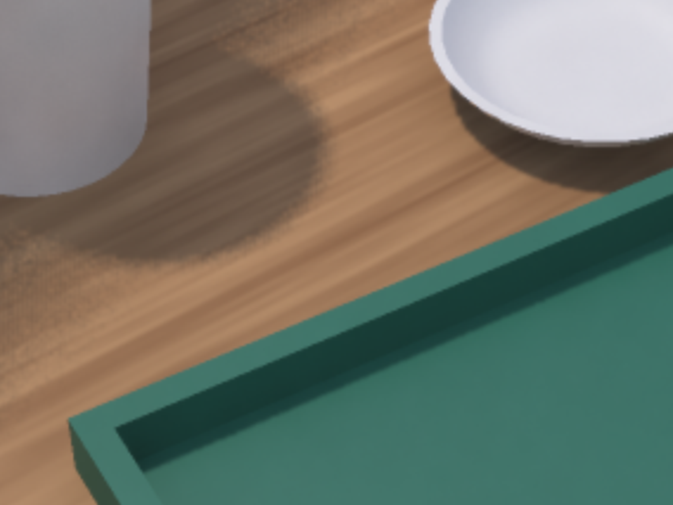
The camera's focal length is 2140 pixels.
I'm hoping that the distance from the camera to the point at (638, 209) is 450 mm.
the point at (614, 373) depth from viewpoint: 456 mm
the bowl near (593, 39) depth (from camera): 535 mm
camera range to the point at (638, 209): 474 mm
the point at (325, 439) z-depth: 444 mm
